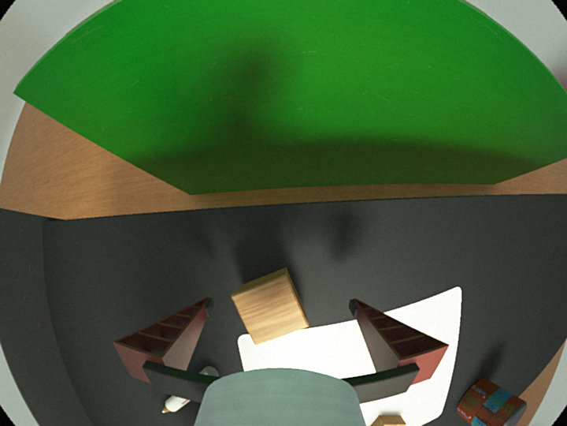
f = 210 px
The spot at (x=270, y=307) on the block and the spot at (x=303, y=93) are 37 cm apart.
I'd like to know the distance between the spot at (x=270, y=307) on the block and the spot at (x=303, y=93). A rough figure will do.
37 cm
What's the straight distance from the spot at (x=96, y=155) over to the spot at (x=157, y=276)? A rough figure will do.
168 cm
